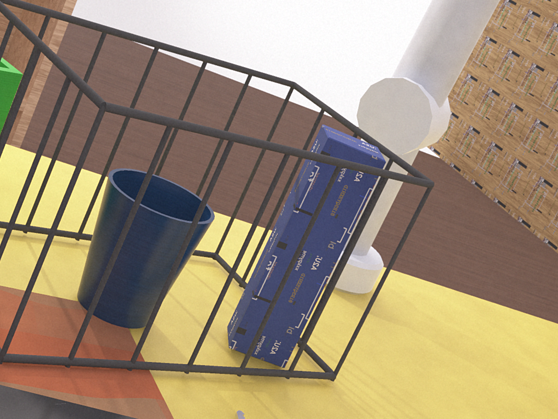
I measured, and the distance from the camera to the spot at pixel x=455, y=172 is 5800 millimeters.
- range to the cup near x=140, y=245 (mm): 768
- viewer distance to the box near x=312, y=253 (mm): 822
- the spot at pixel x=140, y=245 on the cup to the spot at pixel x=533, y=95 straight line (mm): 4919
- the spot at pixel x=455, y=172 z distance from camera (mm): 5800
